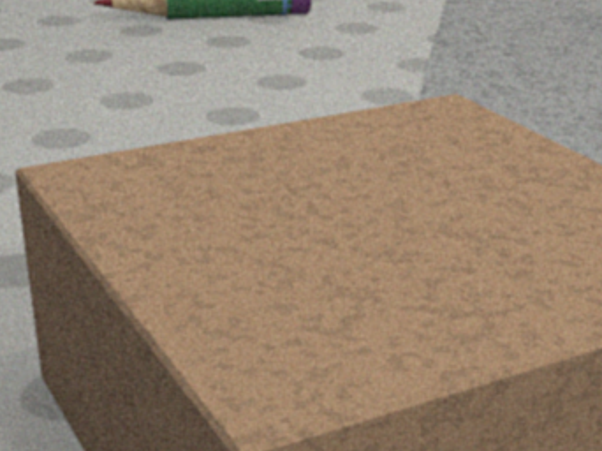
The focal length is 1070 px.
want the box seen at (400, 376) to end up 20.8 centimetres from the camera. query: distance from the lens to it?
14.1 centimetres
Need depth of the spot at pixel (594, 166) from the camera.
20.9 centimetres
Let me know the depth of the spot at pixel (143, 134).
36.4 centimetres
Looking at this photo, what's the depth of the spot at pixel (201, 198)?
19.3 centimetres
